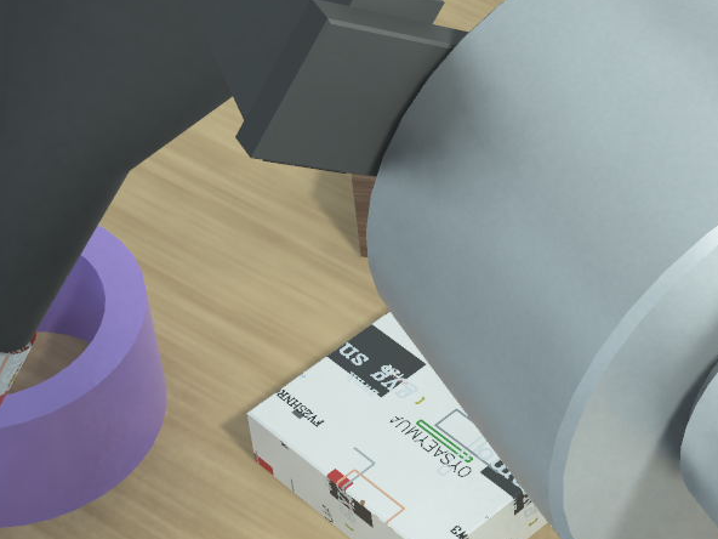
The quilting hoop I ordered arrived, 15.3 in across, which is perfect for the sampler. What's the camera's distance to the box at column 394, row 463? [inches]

approximately 29.9 in

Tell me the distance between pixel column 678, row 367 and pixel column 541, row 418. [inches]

approximately 0.8 in

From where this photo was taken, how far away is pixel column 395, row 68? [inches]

approximately 13.3 in

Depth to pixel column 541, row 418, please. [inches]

approximately 12.6 in

